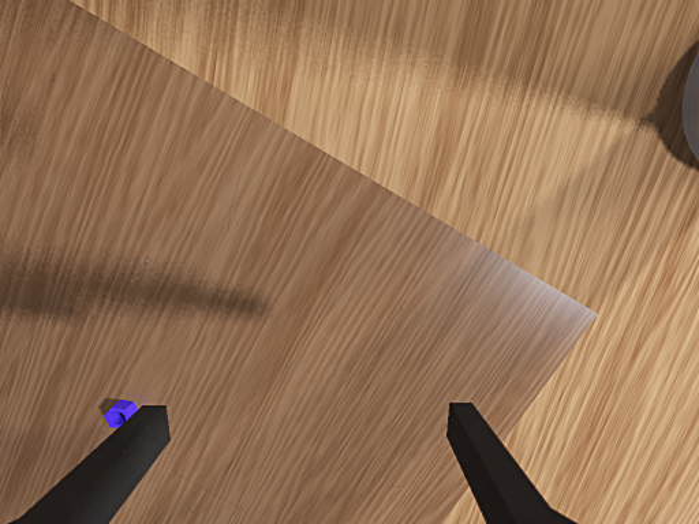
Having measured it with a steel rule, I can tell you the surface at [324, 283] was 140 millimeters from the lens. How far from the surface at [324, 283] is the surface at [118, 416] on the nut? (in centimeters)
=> 13 cm
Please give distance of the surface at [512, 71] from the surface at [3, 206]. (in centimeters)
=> 23.7 cm
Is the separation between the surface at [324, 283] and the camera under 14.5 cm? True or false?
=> true
